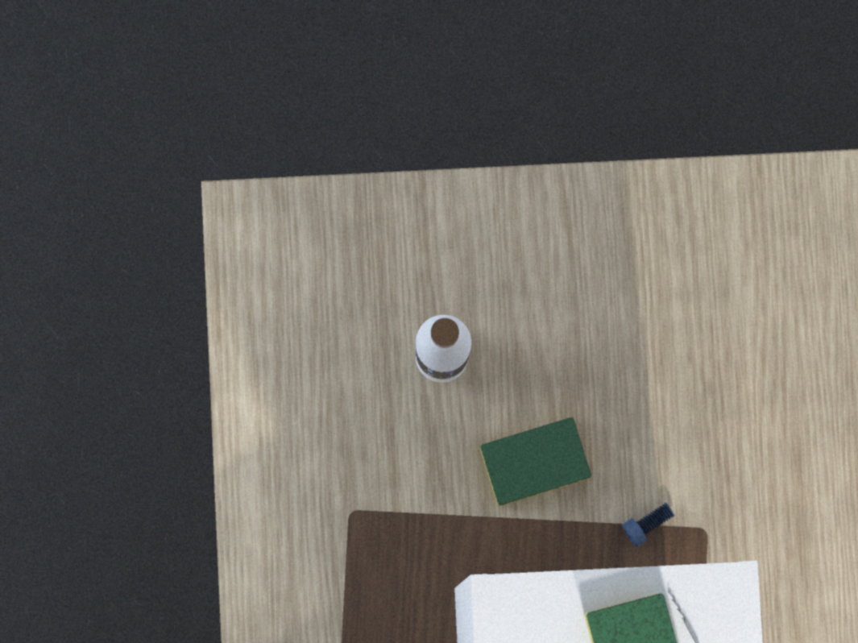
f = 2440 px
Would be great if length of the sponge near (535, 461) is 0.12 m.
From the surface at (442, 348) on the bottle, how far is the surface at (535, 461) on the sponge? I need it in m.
0.23 m.
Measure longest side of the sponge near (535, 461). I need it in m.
0.11 m.
